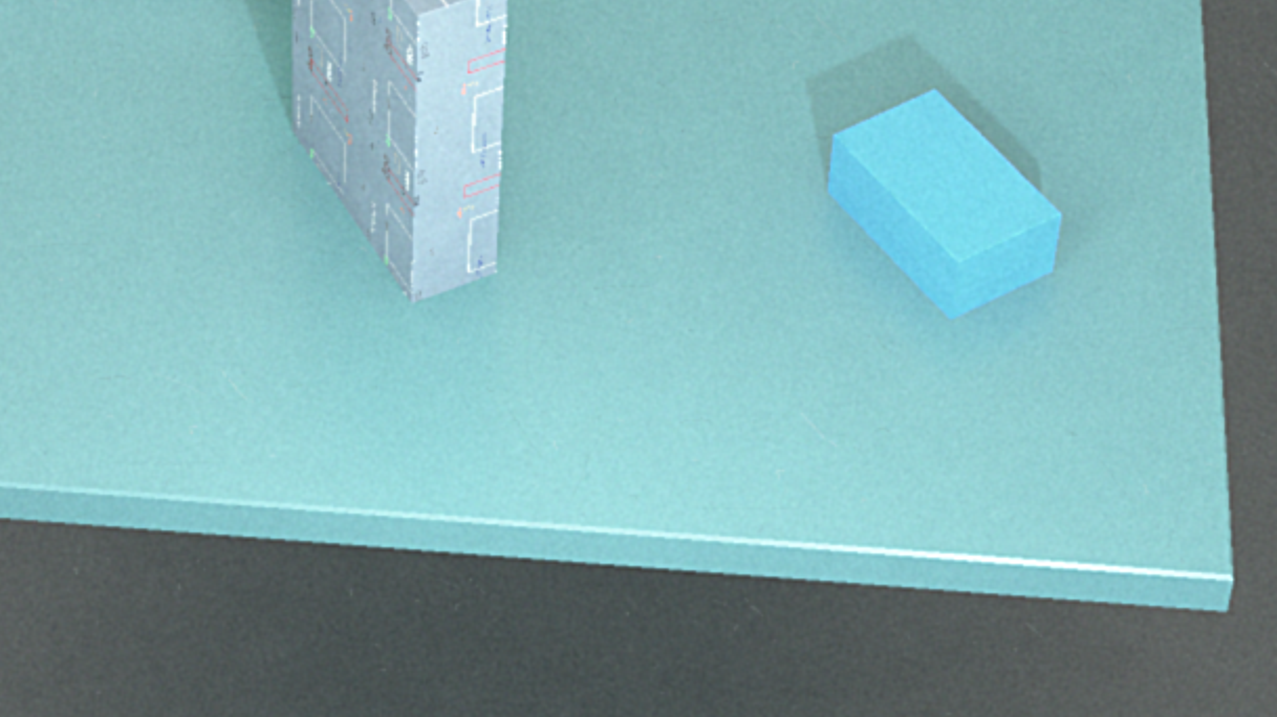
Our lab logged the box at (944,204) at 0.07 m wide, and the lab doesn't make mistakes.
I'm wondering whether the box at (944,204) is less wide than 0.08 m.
Yes.
